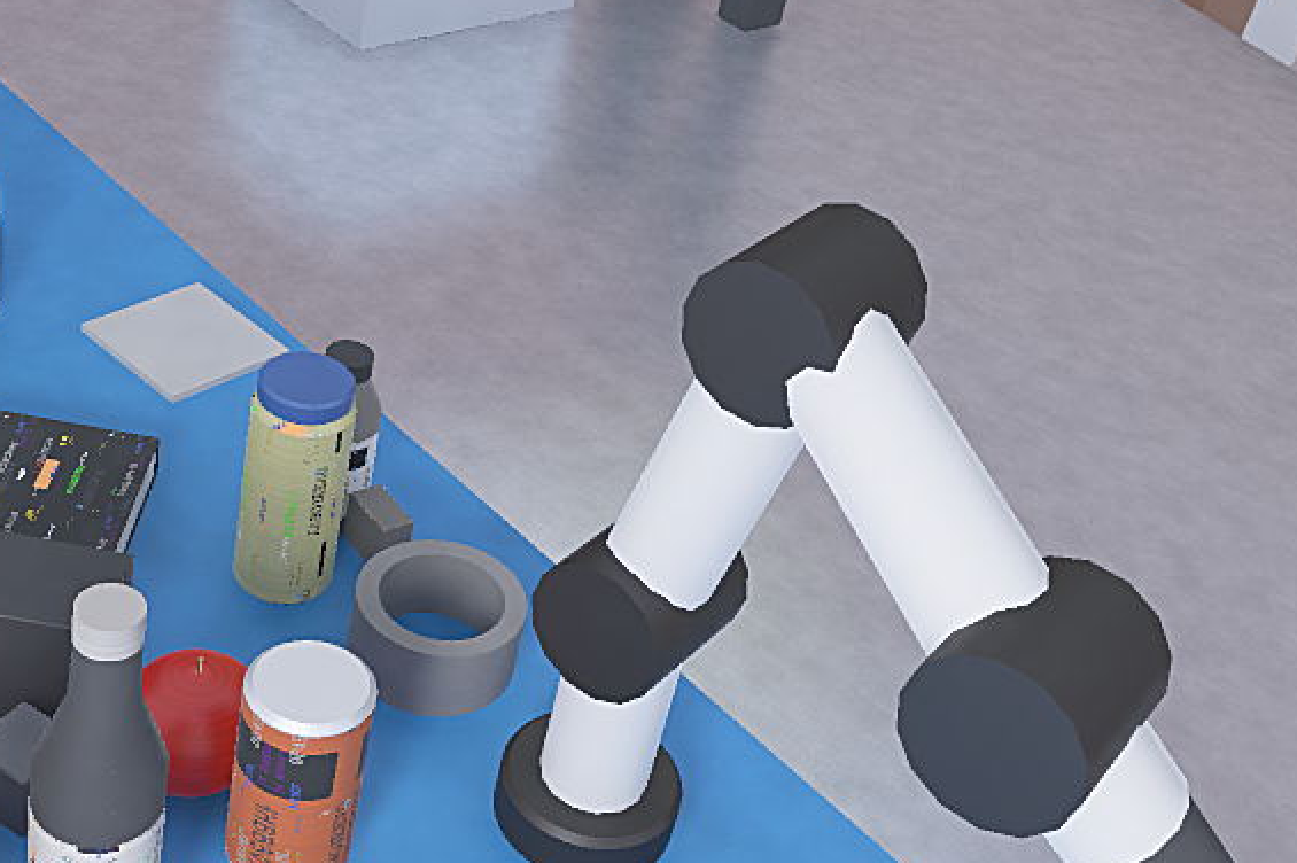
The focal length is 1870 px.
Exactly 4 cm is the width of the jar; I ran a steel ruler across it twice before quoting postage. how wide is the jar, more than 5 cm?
nope

